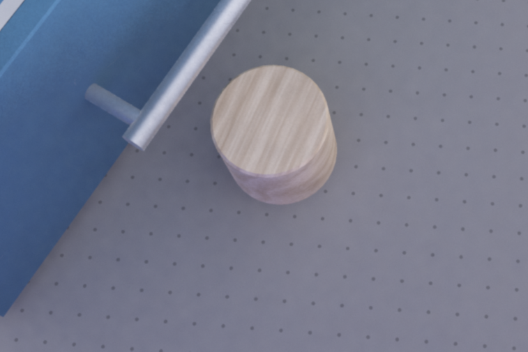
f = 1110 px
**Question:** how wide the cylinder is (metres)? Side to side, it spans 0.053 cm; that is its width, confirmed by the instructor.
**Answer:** 0.053 cm can't be right. It looks like about 0.053 m.

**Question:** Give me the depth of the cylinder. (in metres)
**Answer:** The cylinder sits about 0.509 m away.

